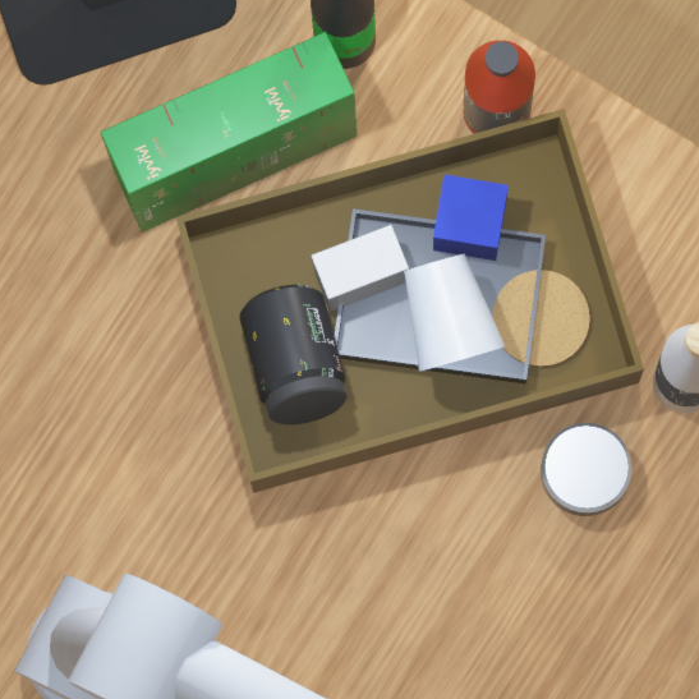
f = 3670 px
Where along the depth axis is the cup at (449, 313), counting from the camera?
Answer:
About 3.39 m from the camera.
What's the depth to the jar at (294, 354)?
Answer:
About 3.39 m from the camera.
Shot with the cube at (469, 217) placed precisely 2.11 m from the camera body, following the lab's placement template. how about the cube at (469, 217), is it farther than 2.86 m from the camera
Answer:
No
